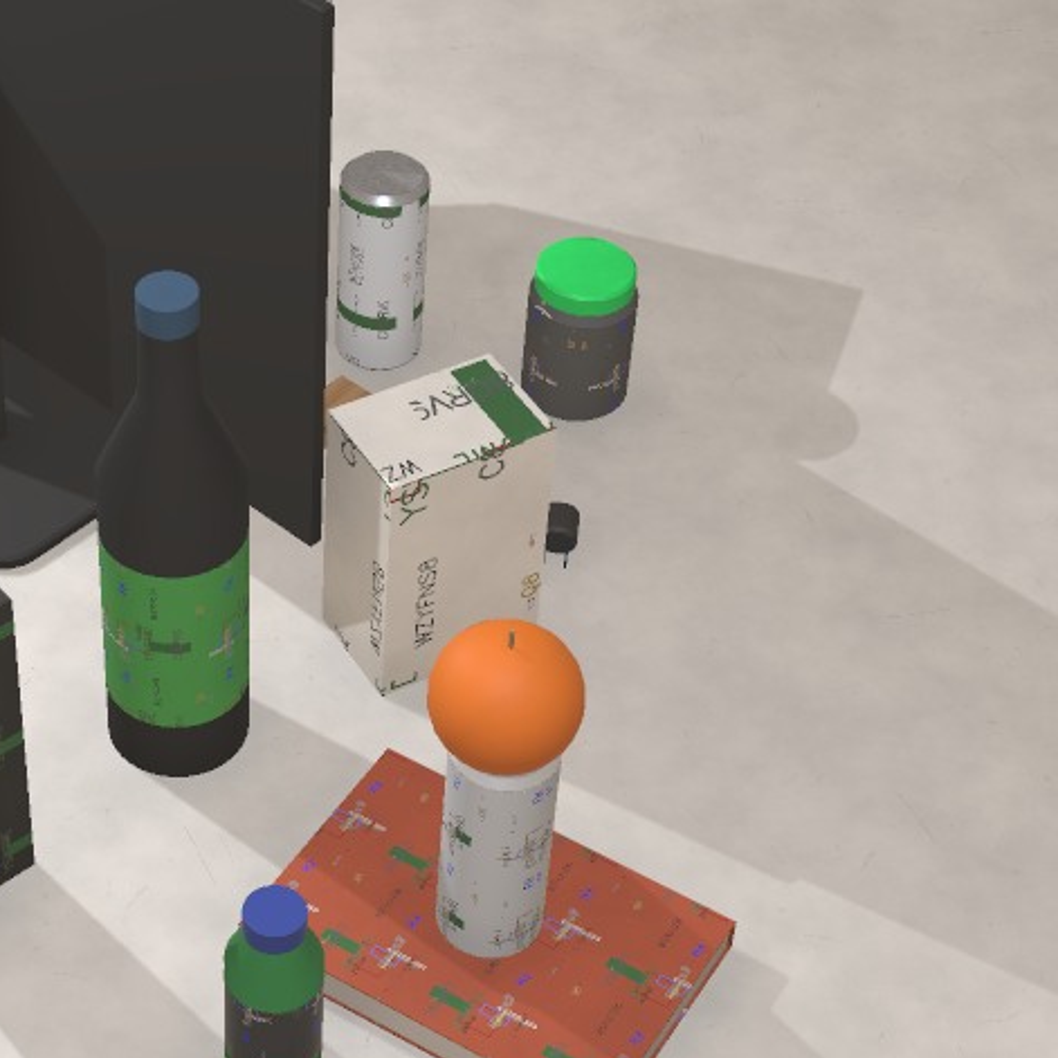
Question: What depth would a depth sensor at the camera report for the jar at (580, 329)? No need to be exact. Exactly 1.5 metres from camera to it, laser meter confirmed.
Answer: 1.5 metres

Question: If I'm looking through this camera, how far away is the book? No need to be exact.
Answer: 1.2 metres

